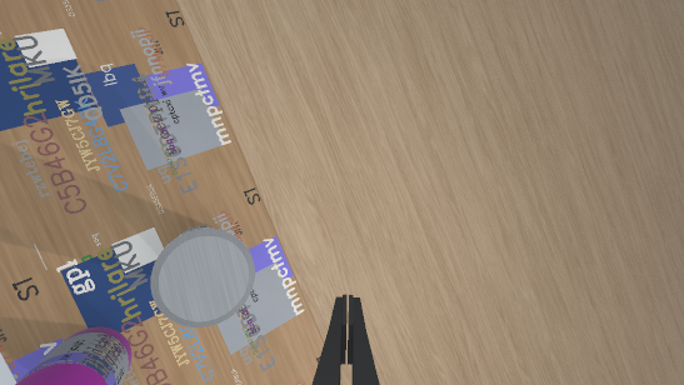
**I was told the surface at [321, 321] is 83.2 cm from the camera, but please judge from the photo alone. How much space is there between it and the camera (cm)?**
115.6 cm.

